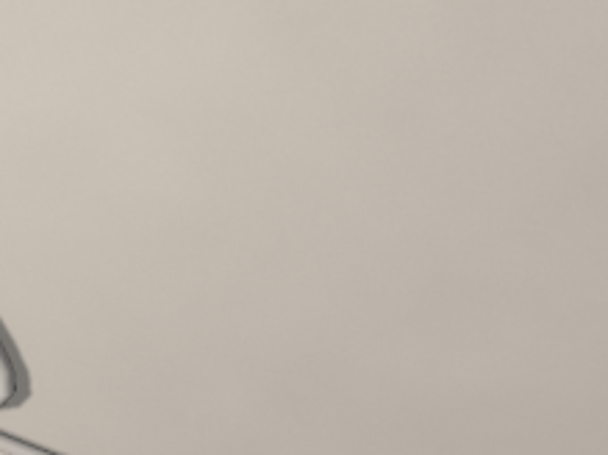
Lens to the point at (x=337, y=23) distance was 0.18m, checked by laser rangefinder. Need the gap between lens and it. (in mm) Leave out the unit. 180
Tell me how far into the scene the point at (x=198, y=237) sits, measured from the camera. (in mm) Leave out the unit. 200
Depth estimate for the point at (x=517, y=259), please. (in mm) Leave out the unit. 191
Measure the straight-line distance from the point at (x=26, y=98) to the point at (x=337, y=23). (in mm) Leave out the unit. 50
